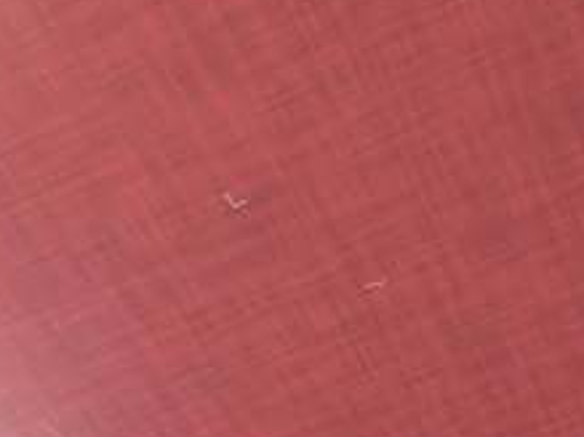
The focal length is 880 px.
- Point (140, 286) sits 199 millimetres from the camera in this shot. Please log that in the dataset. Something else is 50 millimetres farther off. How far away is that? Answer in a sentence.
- That comes to 249 millimetres.
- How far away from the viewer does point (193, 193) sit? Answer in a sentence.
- In camera coordinates, point (193, 193) has a depth of 189 millimetres.
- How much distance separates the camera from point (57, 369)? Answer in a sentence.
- The distance from the camera to point (57, 369) is 208 millimetres.
